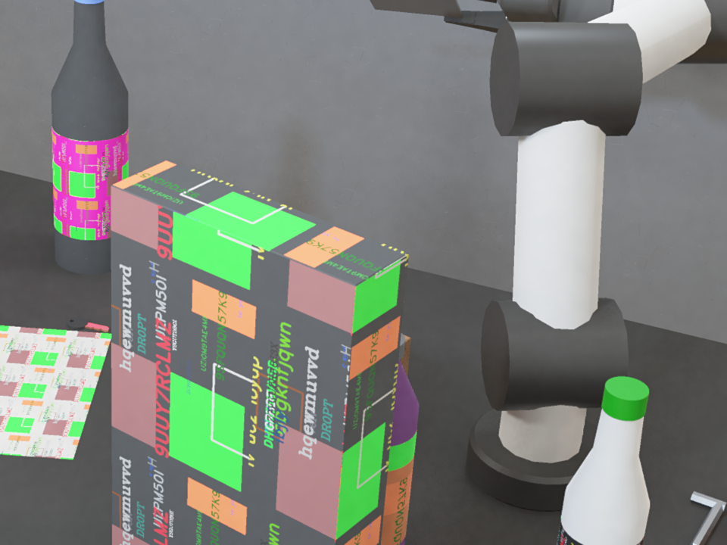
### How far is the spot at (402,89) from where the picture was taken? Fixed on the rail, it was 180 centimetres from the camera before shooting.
180 centimetres.

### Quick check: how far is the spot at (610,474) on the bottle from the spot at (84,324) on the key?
57 centimetres.

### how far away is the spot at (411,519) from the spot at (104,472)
23.5 centimetres.

